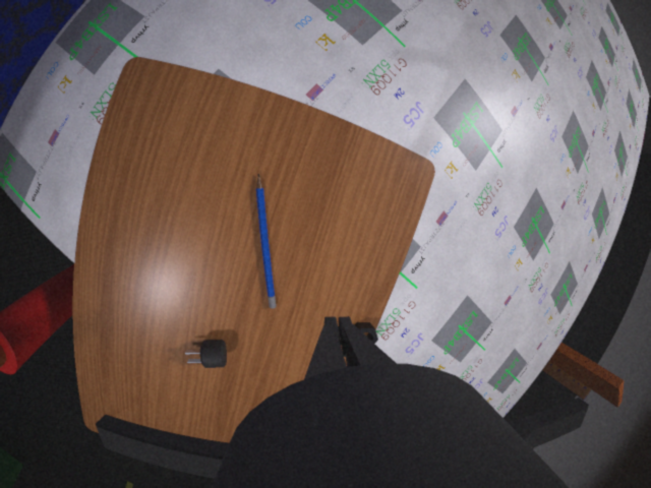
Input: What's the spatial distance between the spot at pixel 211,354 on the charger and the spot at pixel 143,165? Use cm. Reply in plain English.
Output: Measured point to point, the spot at pixel 211,354 on the charger and the spot at pixel 143,165 are 21.4 cm apart.
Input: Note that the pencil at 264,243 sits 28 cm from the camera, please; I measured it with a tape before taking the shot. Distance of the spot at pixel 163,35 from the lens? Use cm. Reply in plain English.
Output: In camera coordinates, the spot at pixel 163,35 has a depth of 21.1 cm.
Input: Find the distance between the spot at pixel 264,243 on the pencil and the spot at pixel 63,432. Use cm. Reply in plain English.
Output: From the spot at pixel 264,243 on the pencil to the spot at pixel 63,432 it is 198.9 cm.
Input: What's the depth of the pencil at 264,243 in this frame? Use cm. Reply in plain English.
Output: Relative to the camera, the pencil at 264,243 sits at a depth of 28 cm.
